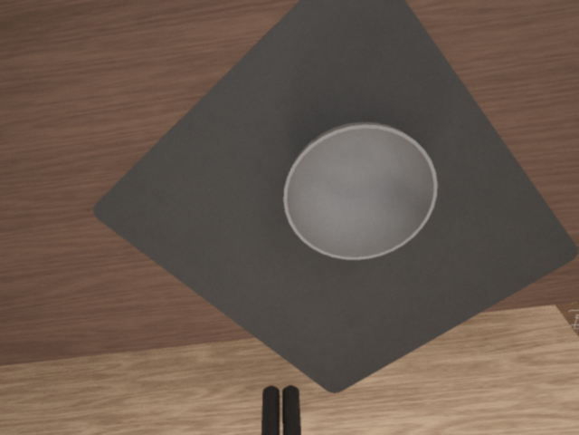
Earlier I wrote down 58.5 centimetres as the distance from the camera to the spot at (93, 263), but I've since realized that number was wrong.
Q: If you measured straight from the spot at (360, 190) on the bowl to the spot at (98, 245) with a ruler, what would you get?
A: roughly 29.1 centimetres
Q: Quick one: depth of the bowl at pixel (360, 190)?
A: roughly 45.4 centimetres
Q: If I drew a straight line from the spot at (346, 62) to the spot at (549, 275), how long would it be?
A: roughly 34.7 centimetres
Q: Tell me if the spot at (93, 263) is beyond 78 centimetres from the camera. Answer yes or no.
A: no
